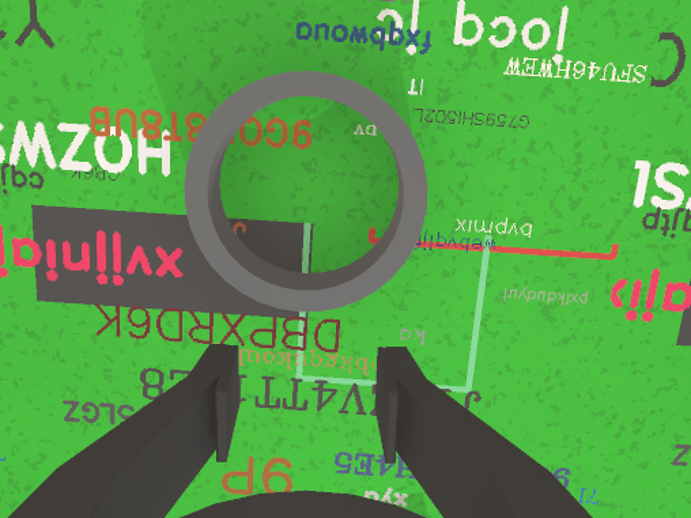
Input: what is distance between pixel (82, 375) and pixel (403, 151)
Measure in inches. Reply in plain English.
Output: That's roughly 7.1 in.
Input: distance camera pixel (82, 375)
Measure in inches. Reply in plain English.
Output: Depth: 11.1 in.
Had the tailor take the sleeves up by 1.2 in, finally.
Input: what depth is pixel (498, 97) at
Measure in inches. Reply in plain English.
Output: About 9.8 in from the camera.
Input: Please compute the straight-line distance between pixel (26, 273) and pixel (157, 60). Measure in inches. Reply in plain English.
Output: Straight line: 4.4 in.
